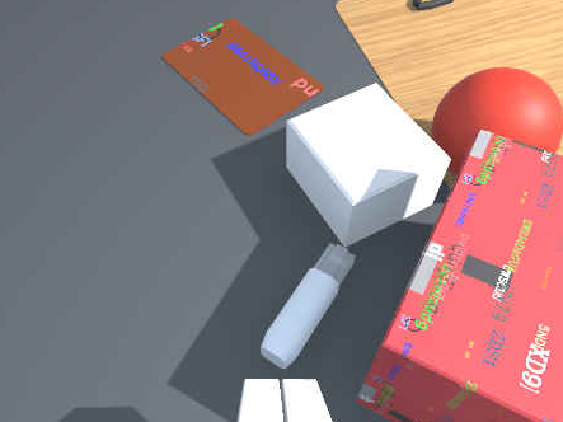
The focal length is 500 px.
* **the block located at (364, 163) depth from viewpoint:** 20.5 cm
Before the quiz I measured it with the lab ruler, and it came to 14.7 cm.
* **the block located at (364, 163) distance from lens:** 14.7 cm
